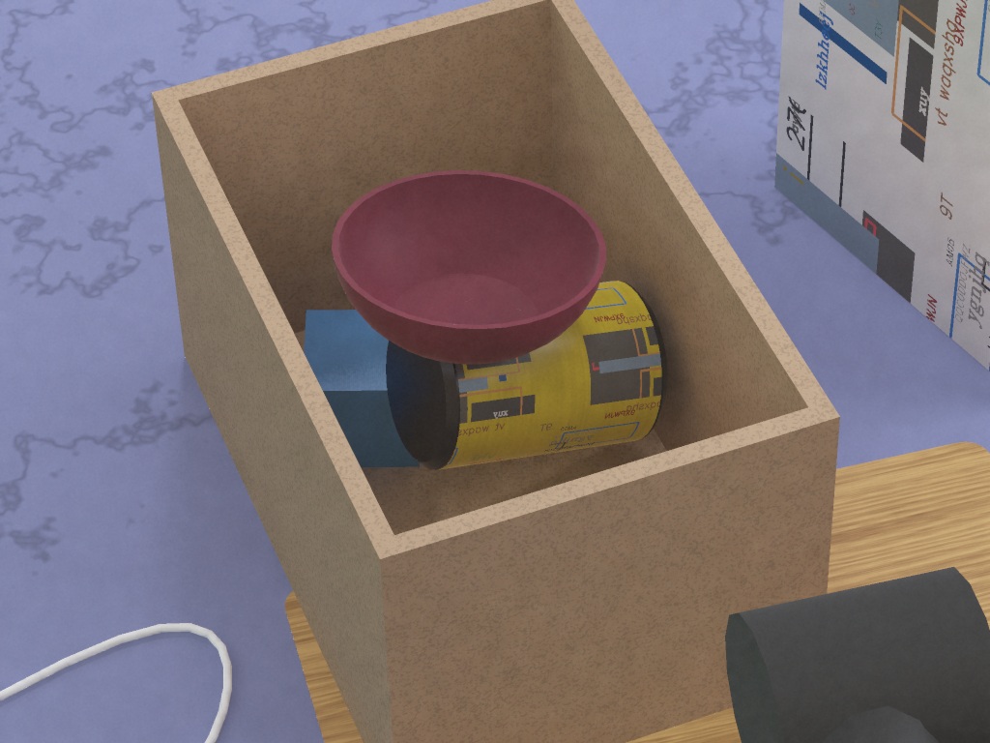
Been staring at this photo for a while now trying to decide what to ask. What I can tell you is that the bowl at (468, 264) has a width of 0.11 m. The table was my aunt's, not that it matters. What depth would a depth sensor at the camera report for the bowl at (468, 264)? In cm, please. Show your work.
Physical span ≈ 11.0 cm (from the question)
Edge pixels: (335, 267), (603, 267)
Span in the image = 603 − 335 = 268 px
Focal length ≈ 3420 px
Depth = focal length × physical span / span in the image = 3420 × 11.0 / 268 = 140.4 cm
